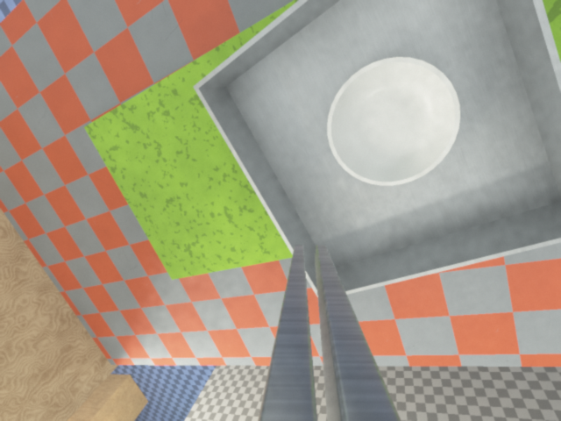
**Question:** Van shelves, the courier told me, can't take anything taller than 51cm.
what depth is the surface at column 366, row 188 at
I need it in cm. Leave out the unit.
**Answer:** 25.1

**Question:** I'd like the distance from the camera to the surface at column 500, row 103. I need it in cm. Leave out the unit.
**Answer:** 19.9

